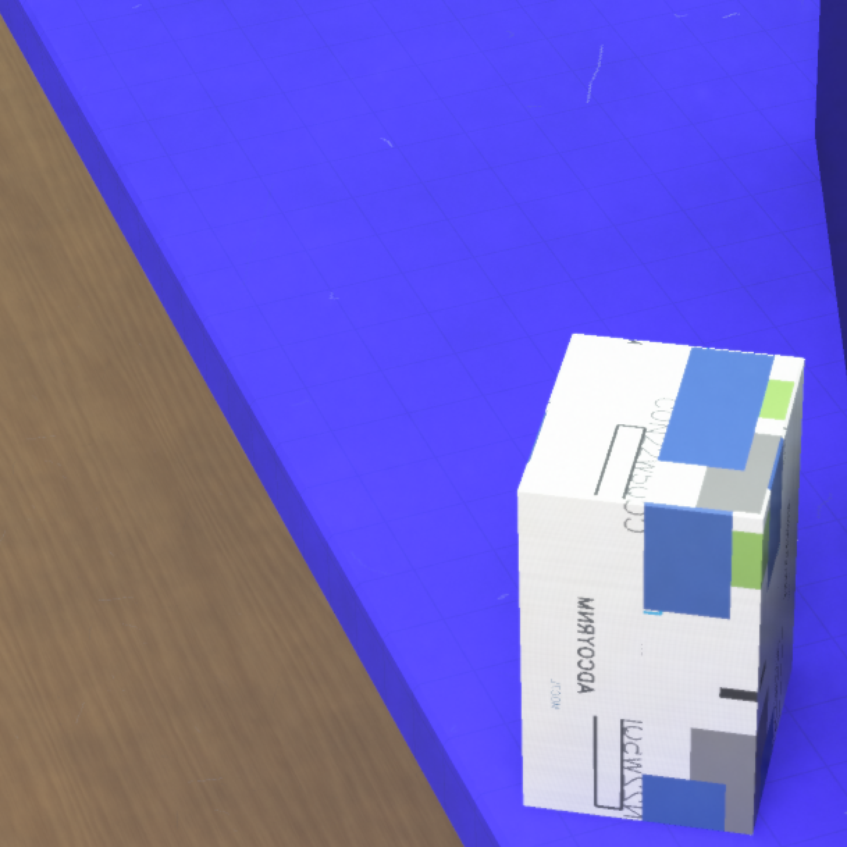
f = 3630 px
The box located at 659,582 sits 96 cm from the camera.
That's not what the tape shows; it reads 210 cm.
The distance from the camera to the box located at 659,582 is 210 cm.
